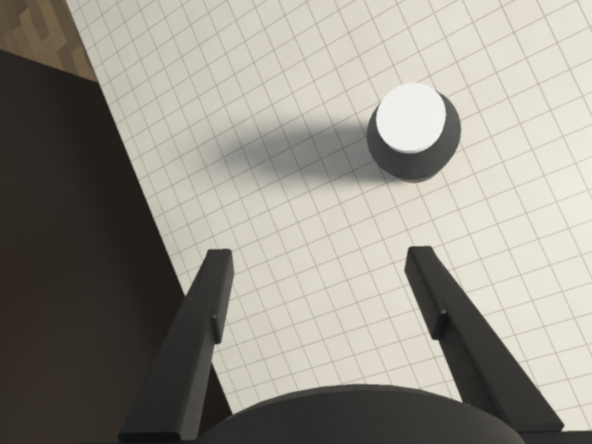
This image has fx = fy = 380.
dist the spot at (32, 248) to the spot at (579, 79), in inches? 28.8 in
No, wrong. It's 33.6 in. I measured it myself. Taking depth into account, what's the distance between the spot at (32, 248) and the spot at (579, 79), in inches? 33.6 in
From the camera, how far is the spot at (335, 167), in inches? 16.1 in
